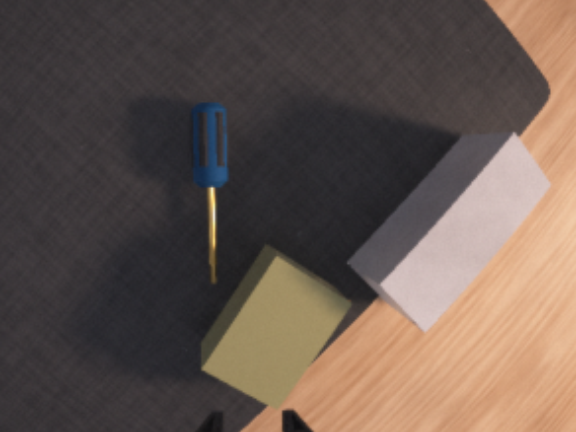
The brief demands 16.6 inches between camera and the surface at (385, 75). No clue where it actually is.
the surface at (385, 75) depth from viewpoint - 10.3 inches.
